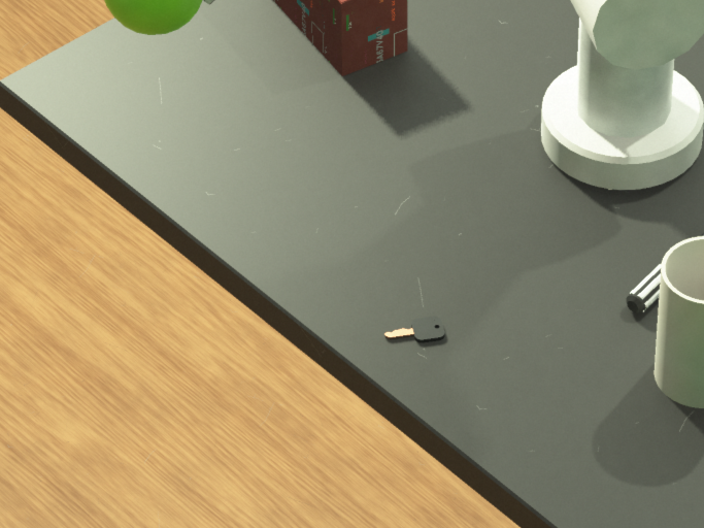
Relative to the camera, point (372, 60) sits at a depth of 3.11 m.
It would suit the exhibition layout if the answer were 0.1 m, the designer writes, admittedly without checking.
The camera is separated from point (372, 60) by 3.11 m.
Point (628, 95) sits 2.97 m from the camera.
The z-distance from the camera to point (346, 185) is 3.01 m.
